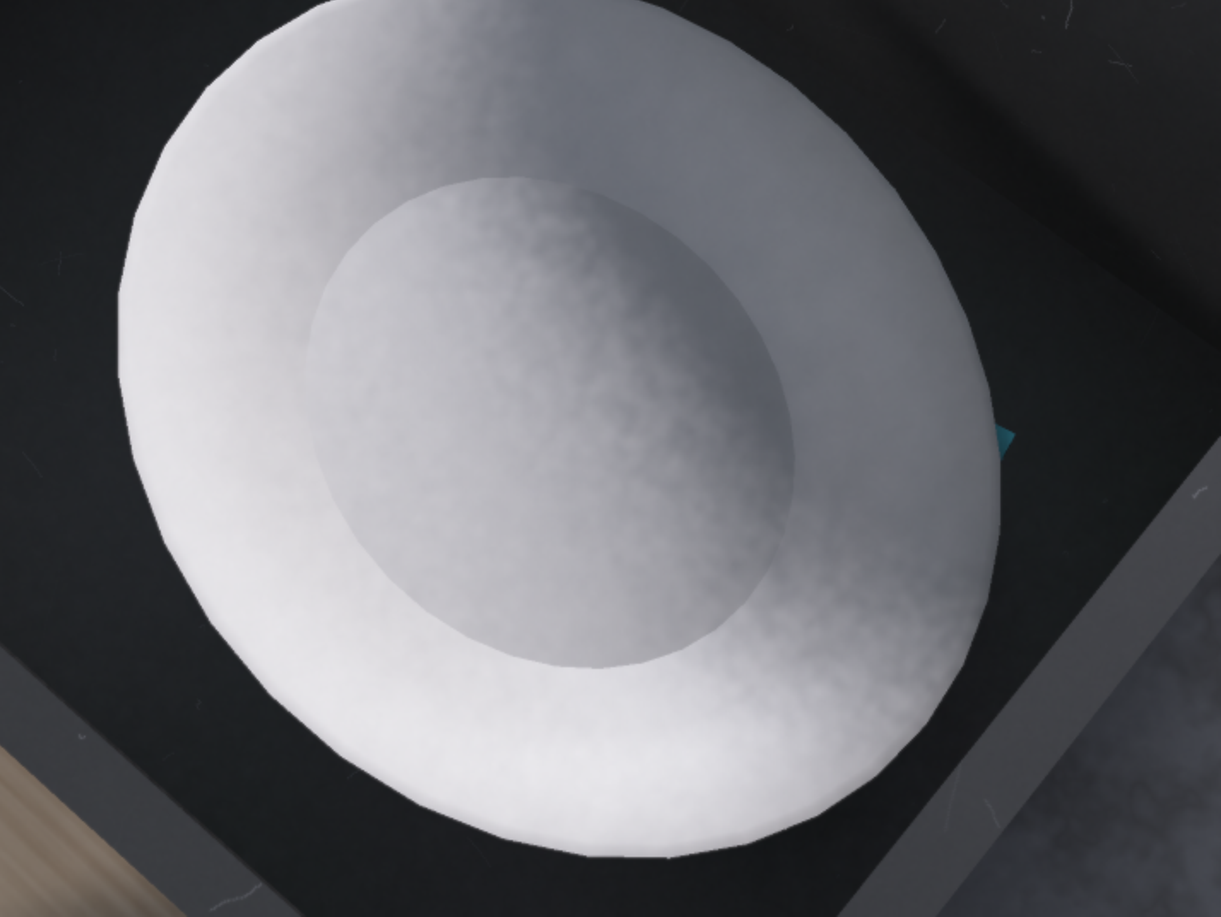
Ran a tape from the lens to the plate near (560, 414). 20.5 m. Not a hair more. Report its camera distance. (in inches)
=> It looks closer to 20.5 inches, so I'd double-check that 20.5 m.
